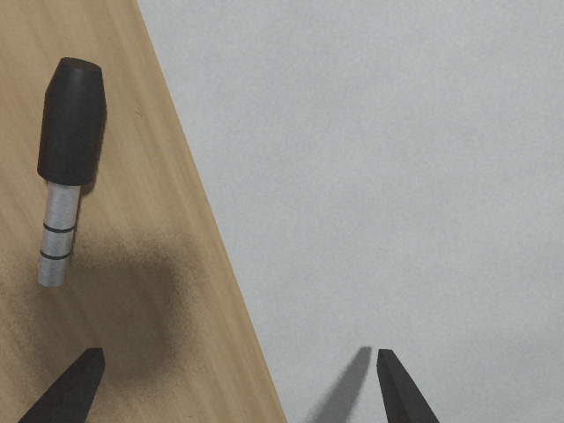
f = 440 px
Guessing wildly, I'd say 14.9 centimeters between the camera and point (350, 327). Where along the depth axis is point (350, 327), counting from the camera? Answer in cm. 12.2
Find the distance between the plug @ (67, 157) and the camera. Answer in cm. 8.8
